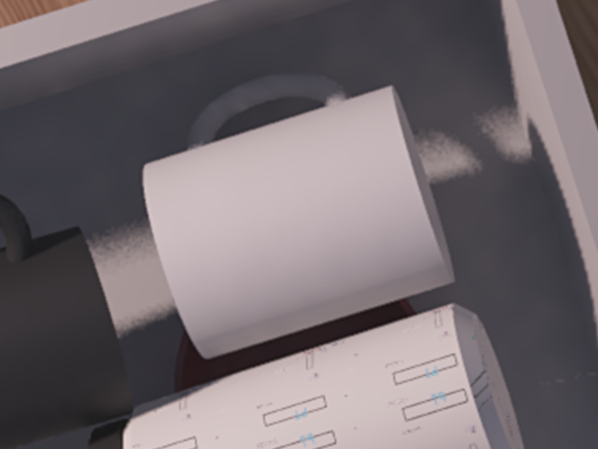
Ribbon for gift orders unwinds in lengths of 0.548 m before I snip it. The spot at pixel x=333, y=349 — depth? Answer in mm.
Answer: Roughly 989 millimeters.
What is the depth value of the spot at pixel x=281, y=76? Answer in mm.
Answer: 1051 millimeters.
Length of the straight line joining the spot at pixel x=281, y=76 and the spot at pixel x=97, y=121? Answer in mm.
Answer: Just about 83 millimeters.
